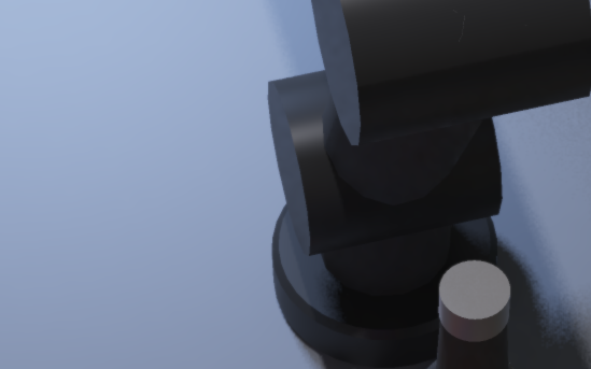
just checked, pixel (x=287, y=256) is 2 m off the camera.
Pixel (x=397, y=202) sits 1.86 m from the camera.
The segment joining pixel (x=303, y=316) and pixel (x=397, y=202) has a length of 0.16 m.
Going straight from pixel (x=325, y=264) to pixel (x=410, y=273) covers 0.07 m.
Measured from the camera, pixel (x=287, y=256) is 2 m away.
